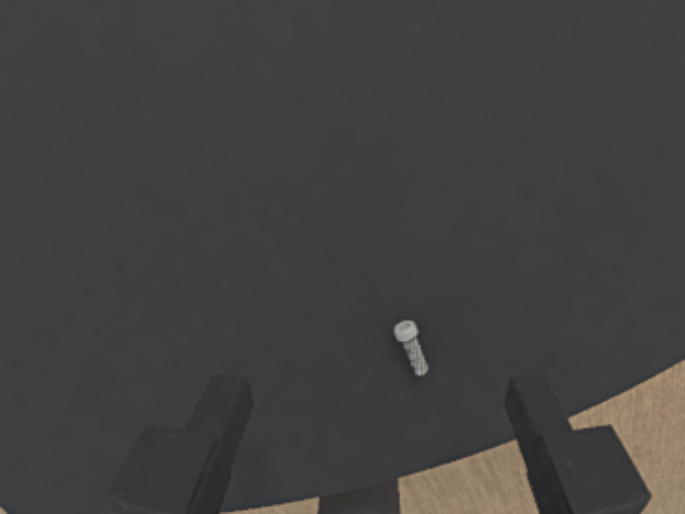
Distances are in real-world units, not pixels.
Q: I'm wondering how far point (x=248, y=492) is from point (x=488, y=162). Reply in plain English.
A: Estimated: 0.227 meters.
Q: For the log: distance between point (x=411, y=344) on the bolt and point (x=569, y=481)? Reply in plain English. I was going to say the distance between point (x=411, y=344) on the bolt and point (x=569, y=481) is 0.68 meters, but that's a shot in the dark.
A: I get 0.09 meters.
